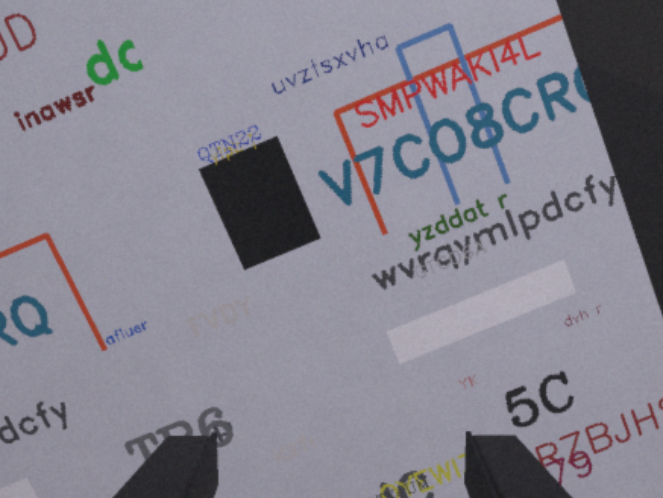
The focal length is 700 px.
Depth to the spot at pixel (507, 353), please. ~20.3 centimeters
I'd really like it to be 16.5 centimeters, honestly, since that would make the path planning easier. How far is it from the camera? ~20.3 centimeters
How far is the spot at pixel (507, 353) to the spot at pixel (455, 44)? ~8.7 centimeters
